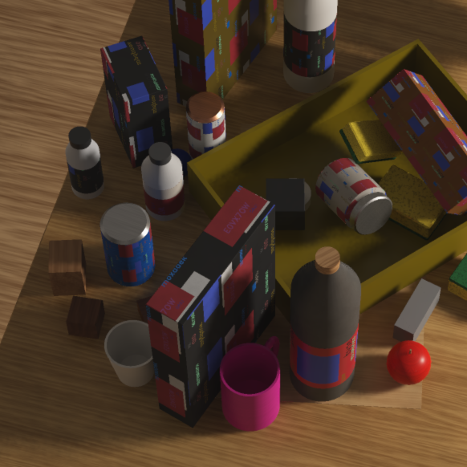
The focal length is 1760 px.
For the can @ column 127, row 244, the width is 0.06 metres.
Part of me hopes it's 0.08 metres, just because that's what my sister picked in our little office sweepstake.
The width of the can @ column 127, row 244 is 0.06 metres.
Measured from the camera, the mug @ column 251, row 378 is 2.37 metres away.
